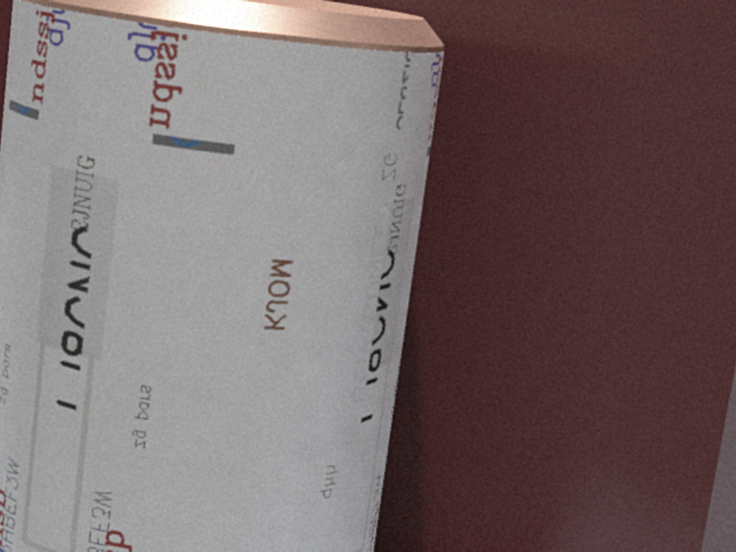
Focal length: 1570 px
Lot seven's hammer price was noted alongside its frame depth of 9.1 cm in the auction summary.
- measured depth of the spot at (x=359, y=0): 30.5 cm
